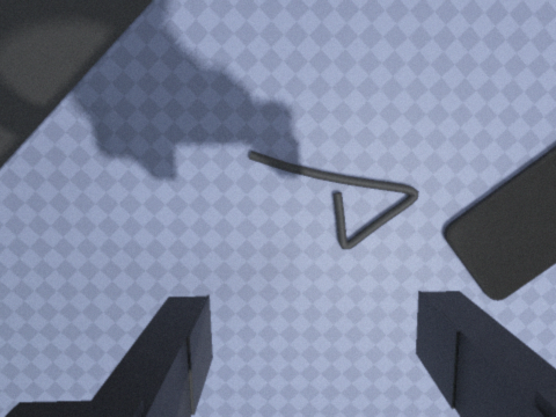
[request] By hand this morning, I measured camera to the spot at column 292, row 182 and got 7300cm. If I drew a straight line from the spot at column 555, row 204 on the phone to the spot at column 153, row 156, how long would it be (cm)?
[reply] 28.6cm
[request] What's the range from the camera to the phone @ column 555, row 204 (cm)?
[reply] 26cm
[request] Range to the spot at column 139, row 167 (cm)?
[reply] 26.6cm
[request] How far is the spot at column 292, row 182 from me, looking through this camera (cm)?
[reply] Roughly 26.7cm. The 7300cm figure must have the wrong number or unit.
